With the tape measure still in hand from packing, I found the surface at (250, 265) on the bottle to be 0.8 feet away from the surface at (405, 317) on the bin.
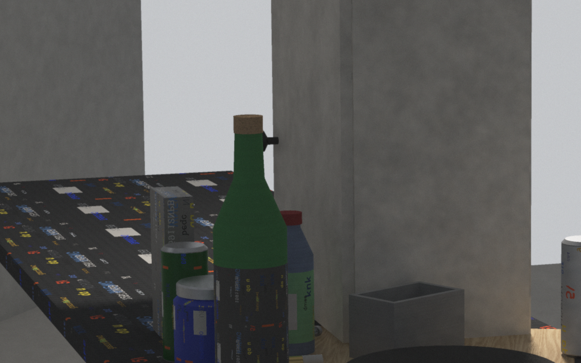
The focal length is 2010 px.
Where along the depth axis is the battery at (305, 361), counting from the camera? around 6.3 feet
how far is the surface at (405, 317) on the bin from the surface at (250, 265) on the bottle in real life 0.8 feet
